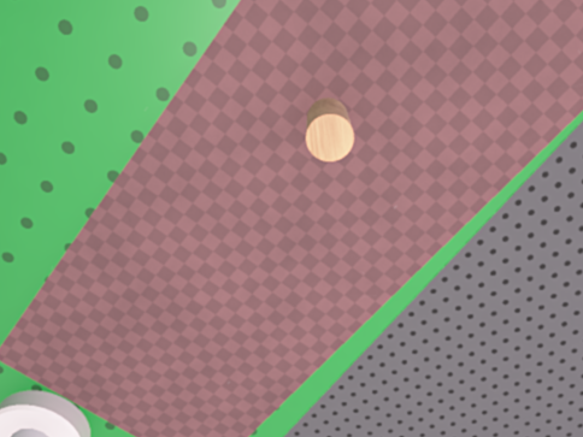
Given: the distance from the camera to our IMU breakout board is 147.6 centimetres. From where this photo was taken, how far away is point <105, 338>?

Around 46.3 centimetres

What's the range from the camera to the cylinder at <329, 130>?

Around 32.9 centimetres

